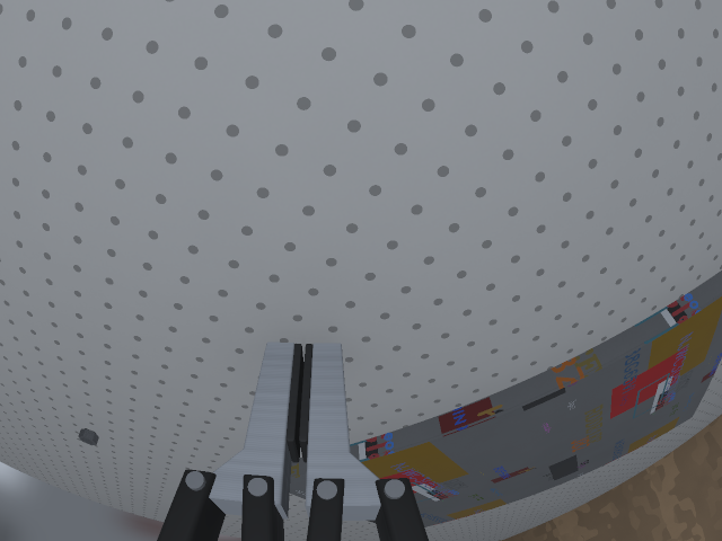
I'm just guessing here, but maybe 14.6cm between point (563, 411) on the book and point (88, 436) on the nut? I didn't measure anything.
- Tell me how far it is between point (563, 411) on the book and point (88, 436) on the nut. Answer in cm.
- They're about 22.9 cm apart.
